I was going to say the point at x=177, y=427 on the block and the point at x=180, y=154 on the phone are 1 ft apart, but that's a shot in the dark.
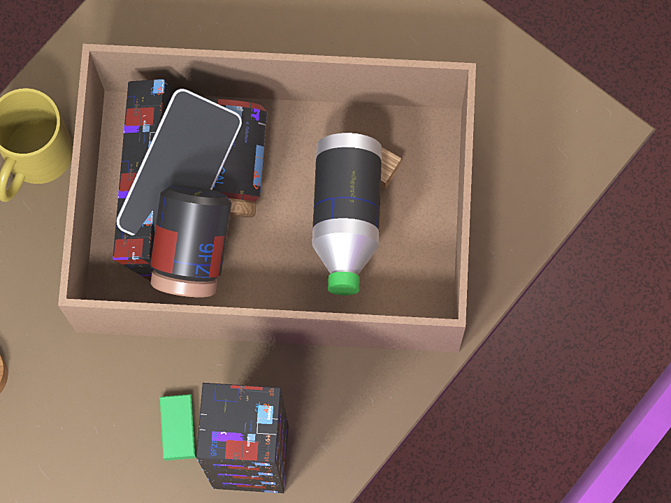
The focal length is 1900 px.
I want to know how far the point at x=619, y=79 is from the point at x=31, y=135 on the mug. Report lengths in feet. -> Approximately 3.7 ft
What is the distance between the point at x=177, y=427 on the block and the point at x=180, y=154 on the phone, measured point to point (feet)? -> Approximately 0.9 ft
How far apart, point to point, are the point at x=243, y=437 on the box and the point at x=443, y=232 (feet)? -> Approximately 1.2 ft
